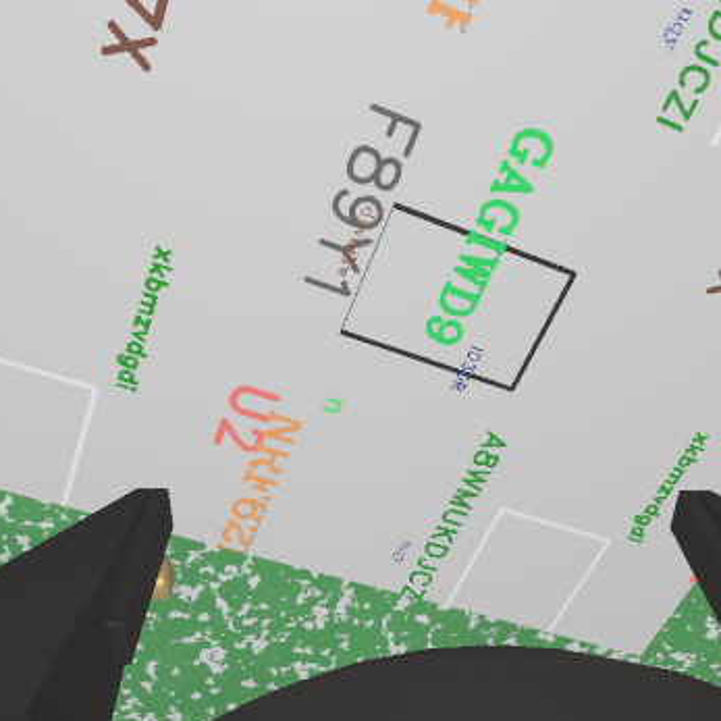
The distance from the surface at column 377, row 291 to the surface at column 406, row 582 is 0.102 m.
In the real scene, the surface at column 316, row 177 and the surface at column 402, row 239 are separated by 0.027 m, point to point.
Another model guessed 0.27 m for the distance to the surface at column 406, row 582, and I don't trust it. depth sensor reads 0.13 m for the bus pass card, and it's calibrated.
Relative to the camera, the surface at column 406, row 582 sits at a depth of 0.258 m.
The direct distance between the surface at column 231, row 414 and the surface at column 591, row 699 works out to 0.186 m.
